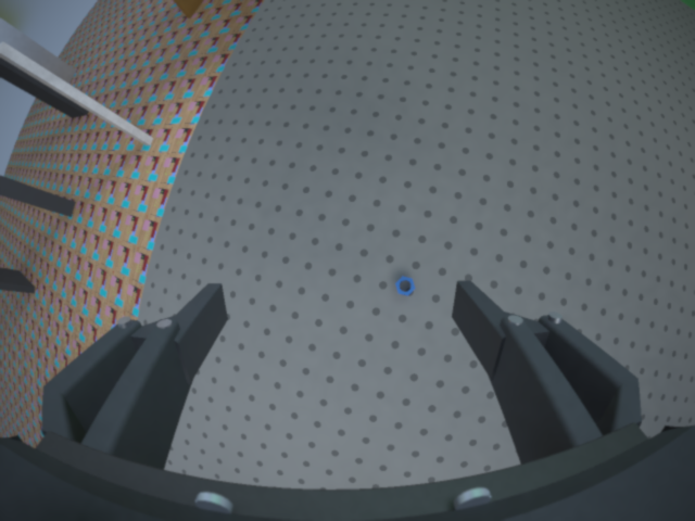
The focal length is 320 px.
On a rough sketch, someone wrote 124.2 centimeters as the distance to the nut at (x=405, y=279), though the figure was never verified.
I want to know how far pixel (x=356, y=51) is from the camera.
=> 27.3 centimeters.
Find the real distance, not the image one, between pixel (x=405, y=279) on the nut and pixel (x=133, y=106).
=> 198.9 centimeters.
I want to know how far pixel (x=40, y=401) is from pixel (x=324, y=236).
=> 264.1 centimeters.
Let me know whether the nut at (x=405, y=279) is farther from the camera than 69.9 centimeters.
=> No.
